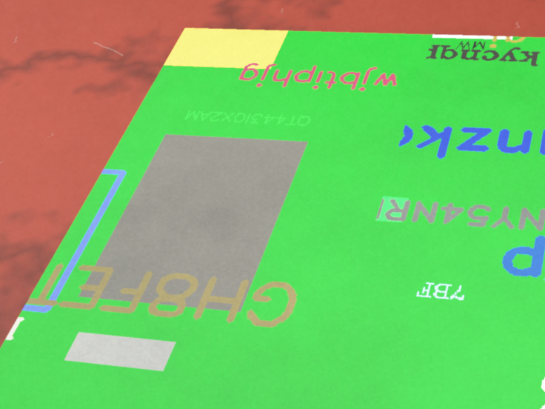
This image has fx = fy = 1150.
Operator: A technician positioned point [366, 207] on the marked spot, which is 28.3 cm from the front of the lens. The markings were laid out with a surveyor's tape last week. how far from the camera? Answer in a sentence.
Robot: The depth is 28.3 cm.
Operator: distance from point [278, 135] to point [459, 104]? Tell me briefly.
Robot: Straight line: 4.9 cm.
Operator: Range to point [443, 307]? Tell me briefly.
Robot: 25.4 cm.
